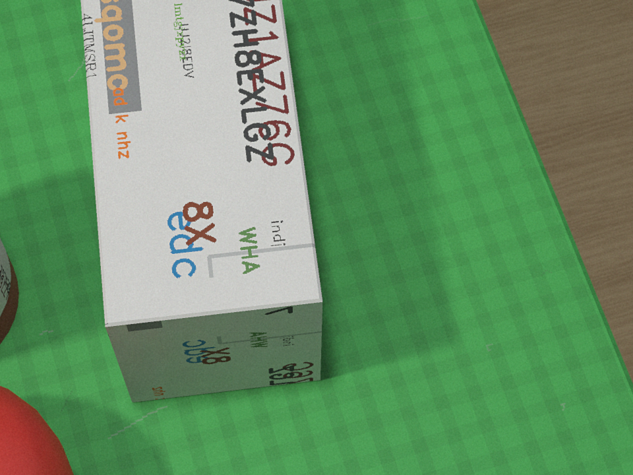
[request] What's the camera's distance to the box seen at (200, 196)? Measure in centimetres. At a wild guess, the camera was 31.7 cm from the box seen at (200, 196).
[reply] 42.9
